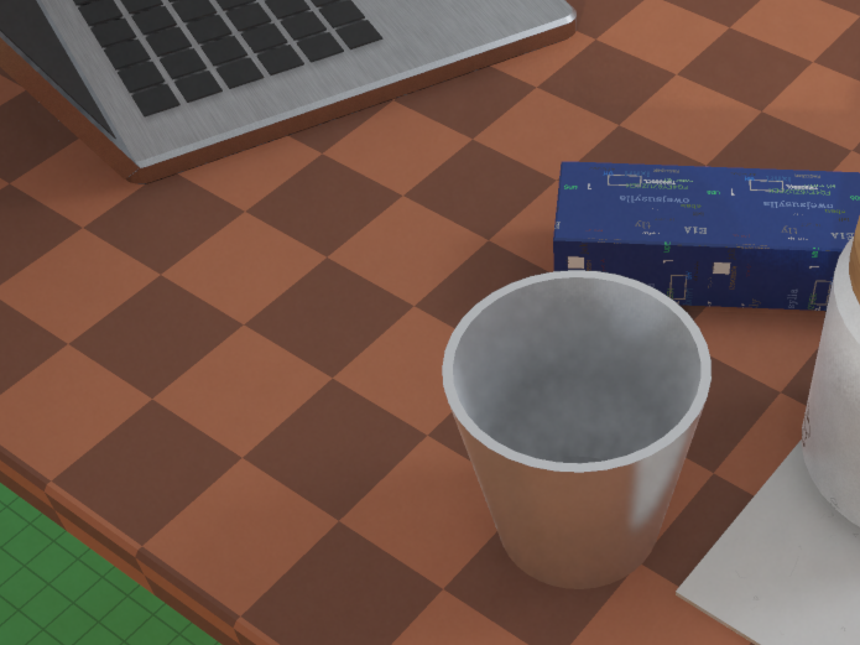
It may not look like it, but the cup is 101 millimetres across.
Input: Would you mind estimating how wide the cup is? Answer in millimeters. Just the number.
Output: 101
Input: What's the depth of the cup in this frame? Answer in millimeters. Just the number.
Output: 587
